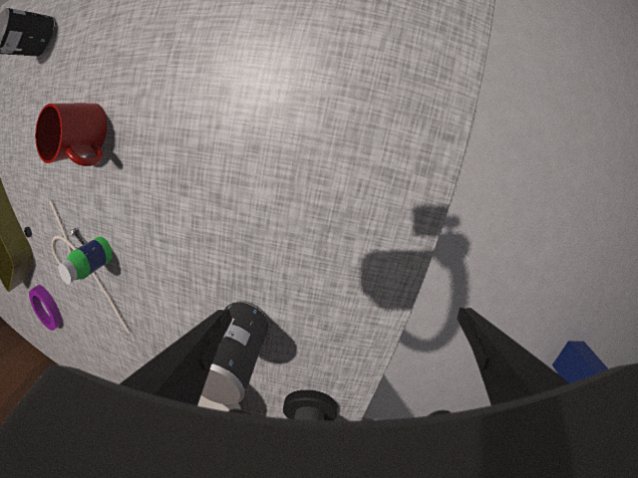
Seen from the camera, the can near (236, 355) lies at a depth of 273 mm.
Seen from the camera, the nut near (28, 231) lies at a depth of 362 mm.
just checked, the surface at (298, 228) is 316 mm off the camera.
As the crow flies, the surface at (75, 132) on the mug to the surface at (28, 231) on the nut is 336 mm.
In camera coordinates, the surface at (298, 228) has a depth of 316 mm.
